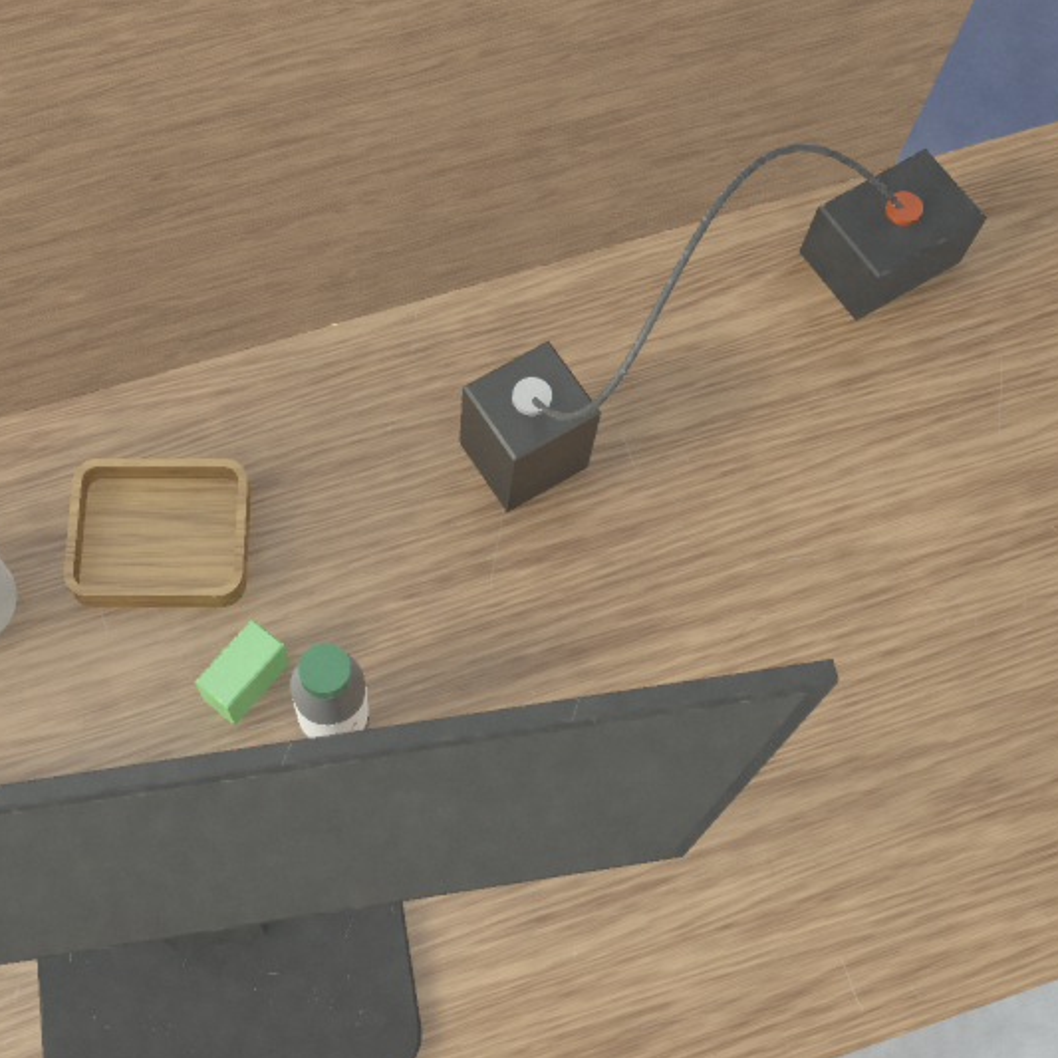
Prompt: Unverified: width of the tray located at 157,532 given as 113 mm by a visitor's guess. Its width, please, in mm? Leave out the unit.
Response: 118

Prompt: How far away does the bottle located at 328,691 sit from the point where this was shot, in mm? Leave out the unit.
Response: 848

